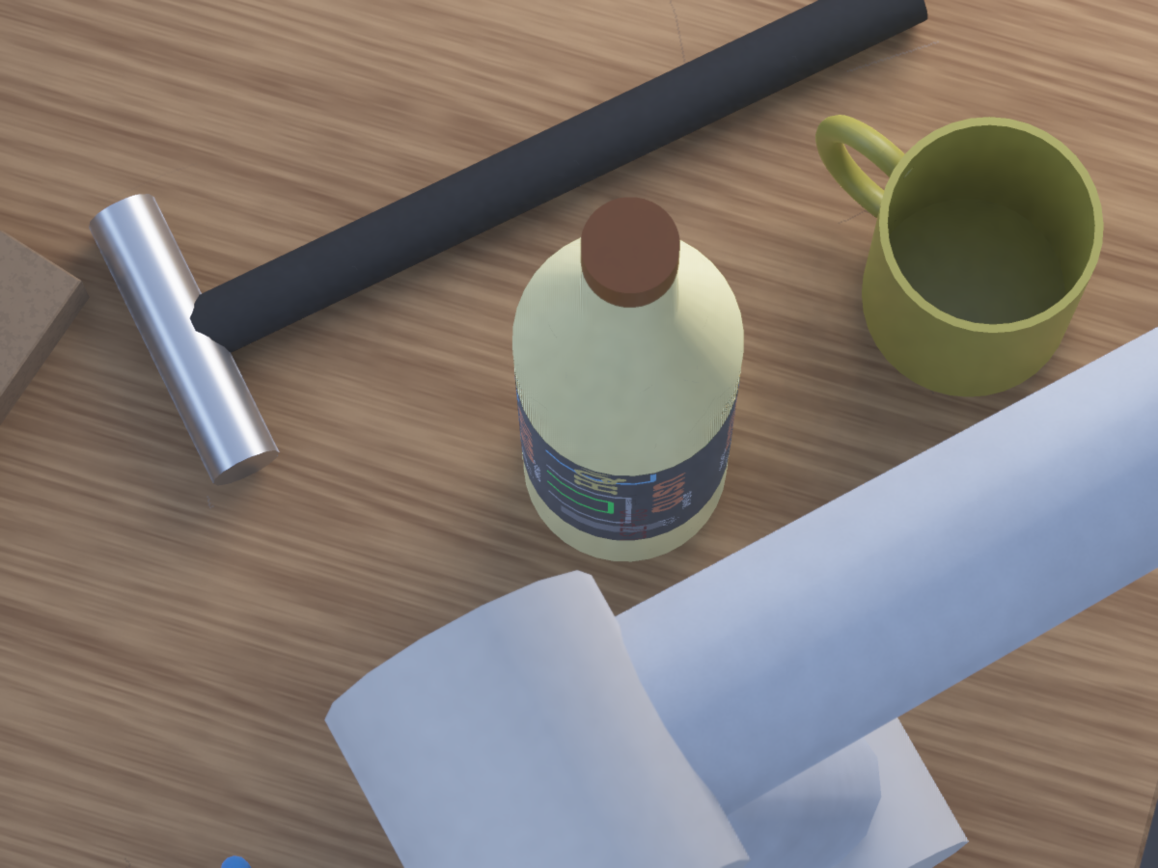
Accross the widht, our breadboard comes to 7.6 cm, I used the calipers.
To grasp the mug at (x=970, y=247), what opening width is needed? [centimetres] 9
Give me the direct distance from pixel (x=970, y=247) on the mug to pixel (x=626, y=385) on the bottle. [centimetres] 27
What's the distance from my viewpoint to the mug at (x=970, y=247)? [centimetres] 149
